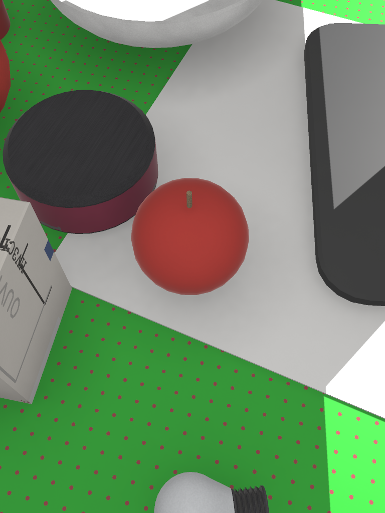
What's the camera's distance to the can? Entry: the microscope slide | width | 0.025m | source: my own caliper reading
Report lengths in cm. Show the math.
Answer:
Physical size ≈ 8.3 cm
Edges: (17, 194), (152, 127)
Apparent size = √((152 - 17)² + (194 - 127)²) = 151 px
Focal length ≈ 510 px
Depth = focal length × physical size / apparent size = 510 × 8.3 / 151 = 28.0 cm
